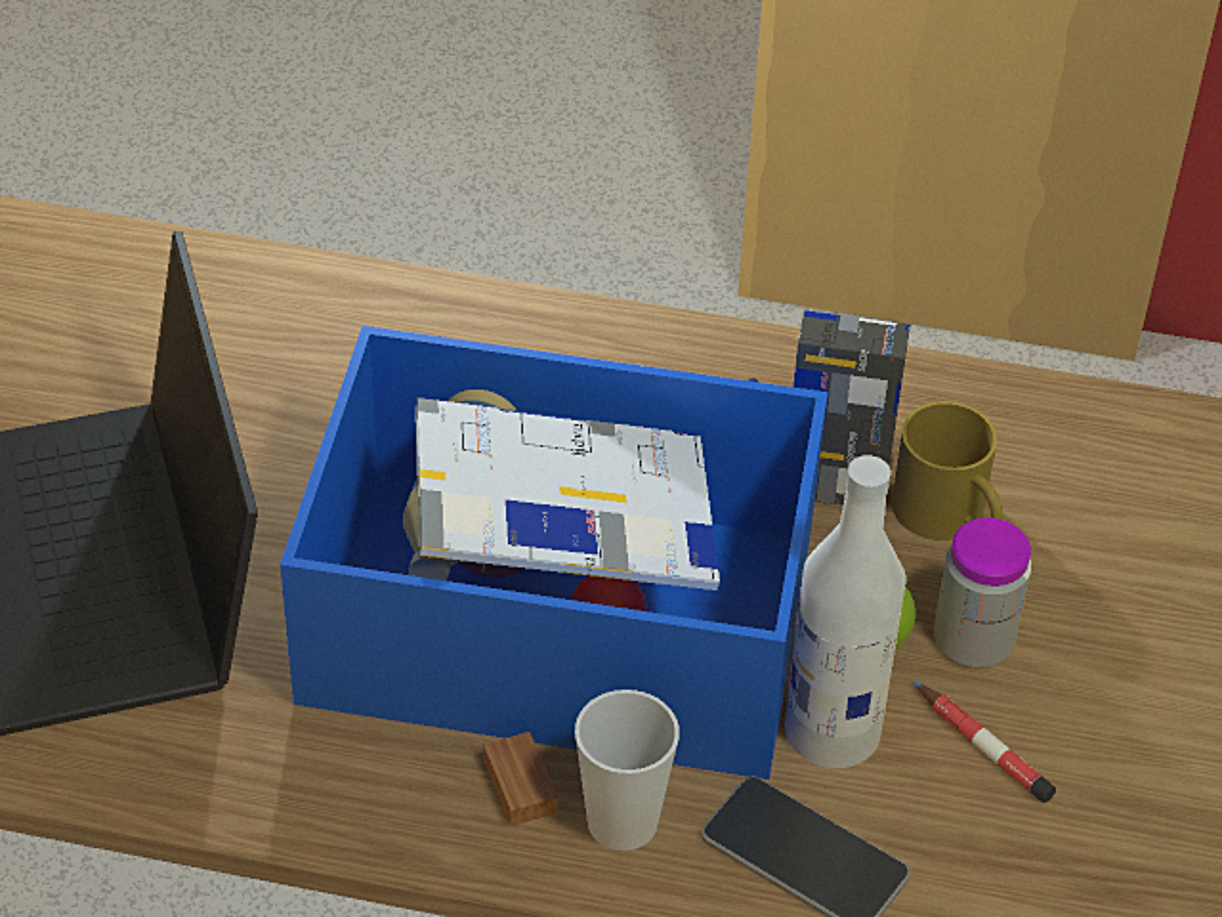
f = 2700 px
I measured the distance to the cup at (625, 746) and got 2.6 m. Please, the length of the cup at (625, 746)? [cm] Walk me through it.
Distance from the camera = 260.0 cm (given)
Edges: (627, 690), (627, 849)
Size in the image = 849 − 690 = 159 px
Real size = distance from the camera × size in the image ÷ focal length = 260.0 × 159 ÷ 2700 = 15.3 cm
